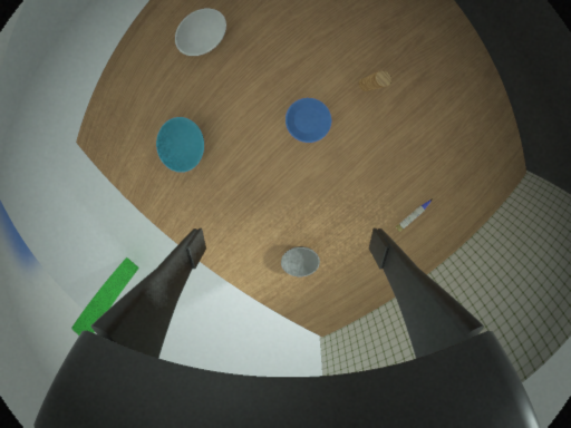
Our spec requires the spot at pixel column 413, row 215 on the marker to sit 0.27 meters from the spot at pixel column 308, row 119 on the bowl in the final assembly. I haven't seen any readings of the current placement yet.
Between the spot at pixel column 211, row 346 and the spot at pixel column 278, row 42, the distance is 2.792 meters.
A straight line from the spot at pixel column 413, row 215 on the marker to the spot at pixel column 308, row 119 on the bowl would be 0.3 meters long.
